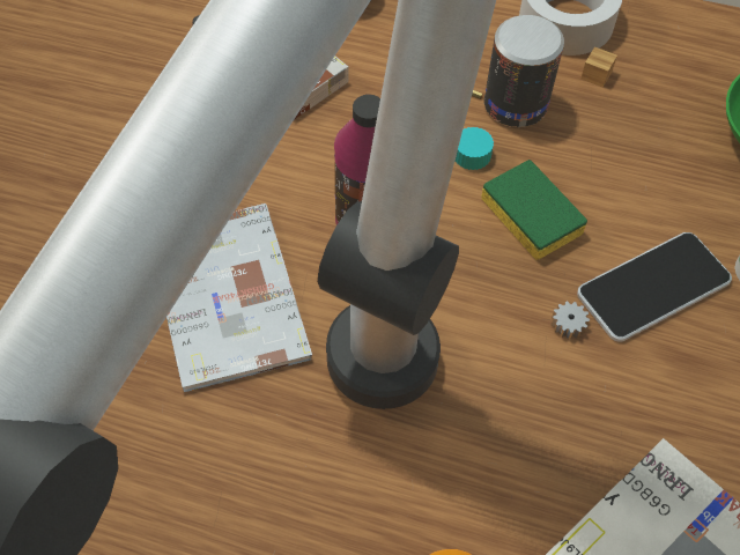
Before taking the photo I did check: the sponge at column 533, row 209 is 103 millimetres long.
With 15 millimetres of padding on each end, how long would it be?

133 millimetres

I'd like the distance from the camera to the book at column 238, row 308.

roughly 1065 millimetres

